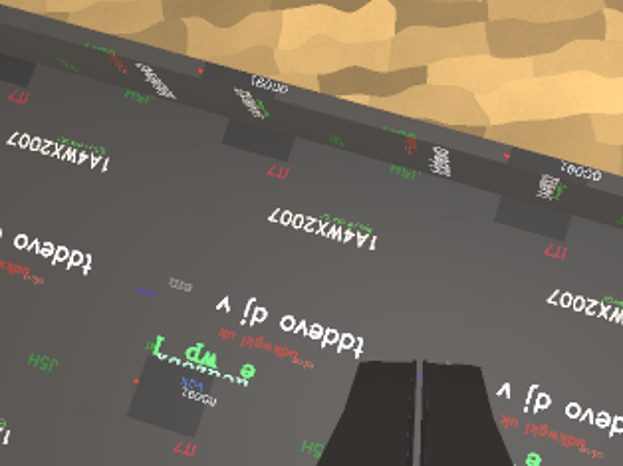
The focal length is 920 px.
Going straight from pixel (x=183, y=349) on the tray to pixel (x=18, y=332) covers 4.6 centimetres.
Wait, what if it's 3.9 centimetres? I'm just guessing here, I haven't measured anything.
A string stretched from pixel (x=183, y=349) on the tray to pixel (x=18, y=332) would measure 4.6 centimetres.
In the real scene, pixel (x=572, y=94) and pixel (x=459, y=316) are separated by 7 centimetres, point to point.
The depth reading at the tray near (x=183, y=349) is 25.2 centimetres.
